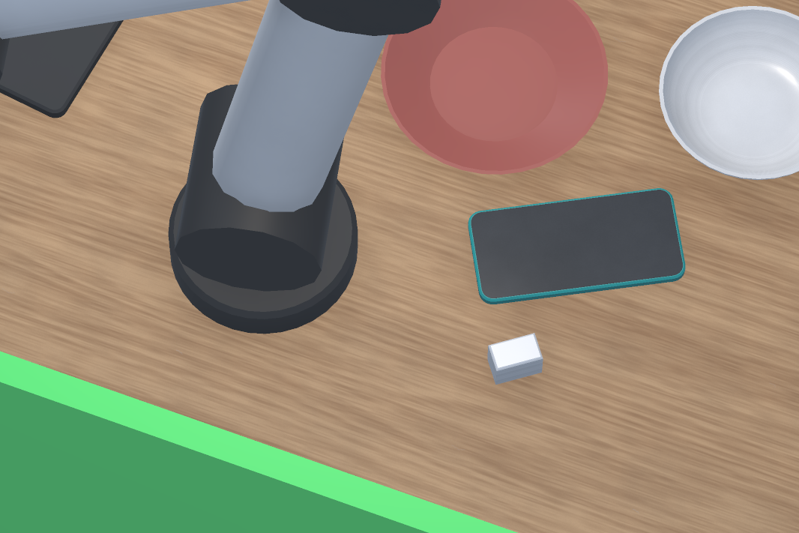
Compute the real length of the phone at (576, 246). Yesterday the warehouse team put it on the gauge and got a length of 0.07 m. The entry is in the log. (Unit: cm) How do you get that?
Real span = 7.0 cm (given)
No estimate is needed, so the answer is 7.0 cm.
